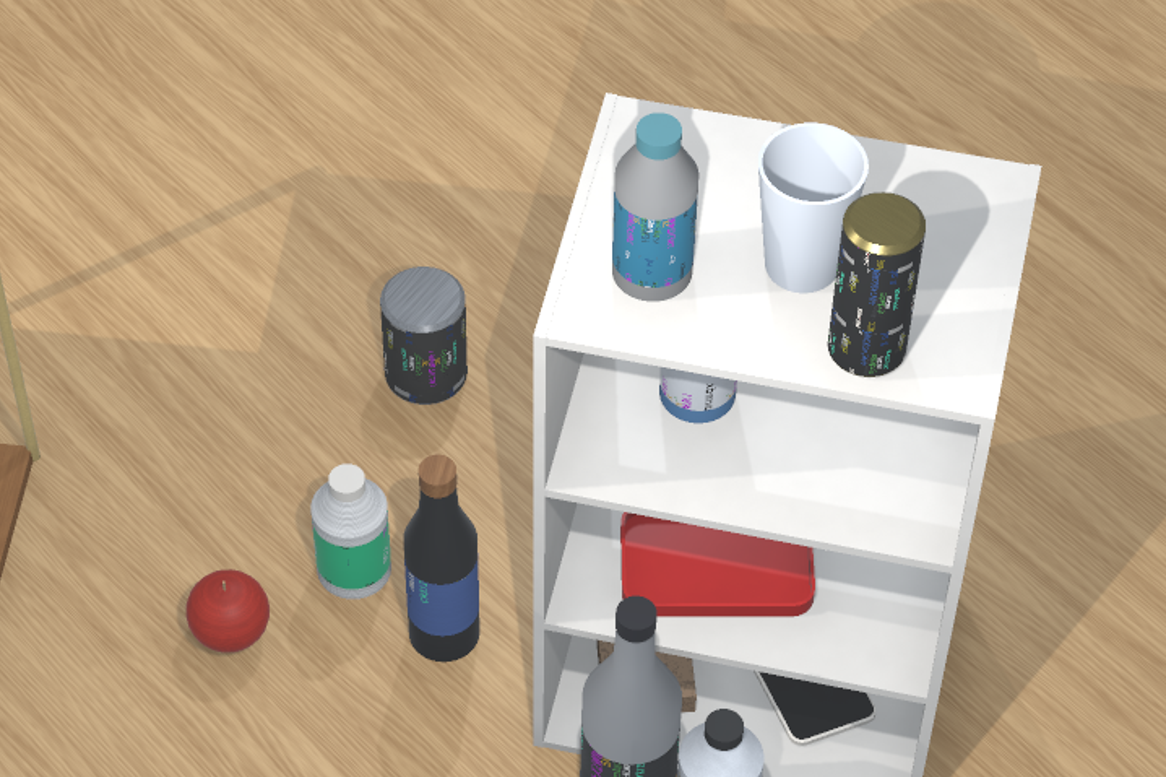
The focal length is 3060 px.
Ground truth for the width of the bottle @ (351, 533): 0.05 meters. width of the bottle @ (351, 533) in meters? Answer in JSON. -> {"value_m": 0.05}
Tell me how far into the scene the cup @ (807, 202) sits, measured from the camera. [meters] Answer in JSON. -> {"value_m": 1.66}
